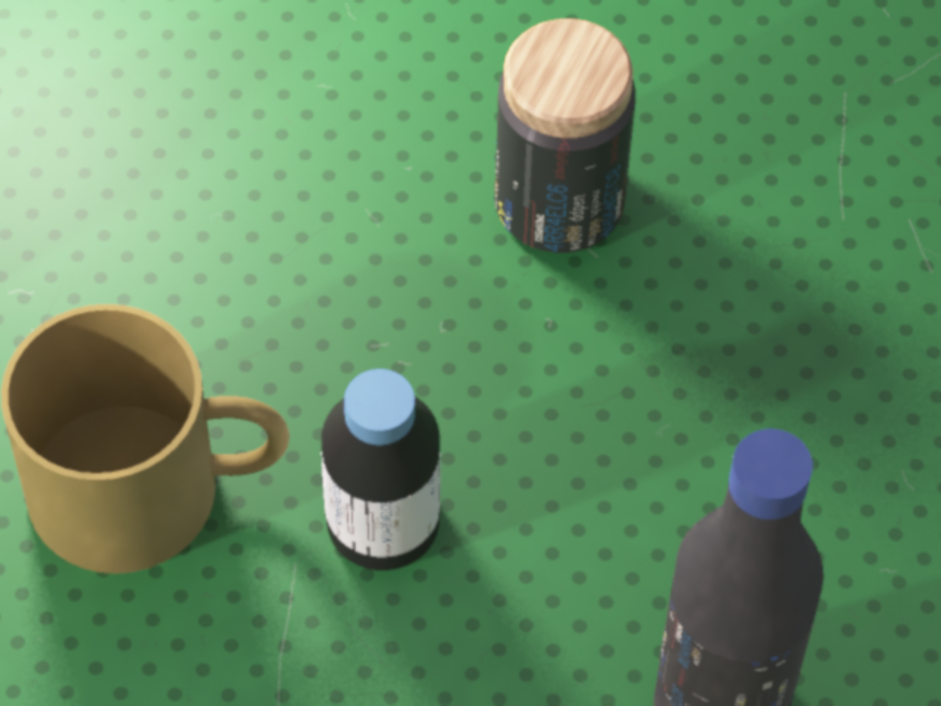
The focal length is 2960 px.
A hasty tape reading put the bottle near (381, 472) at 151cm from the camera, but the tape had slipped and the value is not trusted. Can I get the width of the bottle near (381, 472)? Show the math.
Depth: about 129.7 cm
Edge pixels: (322, 469), (438, 469)
Size in pixels = 438 - 322 = 116 px
True size = depth * size in pixels / focal length = 129.7 * 116 / 2960 = 5.1 cm
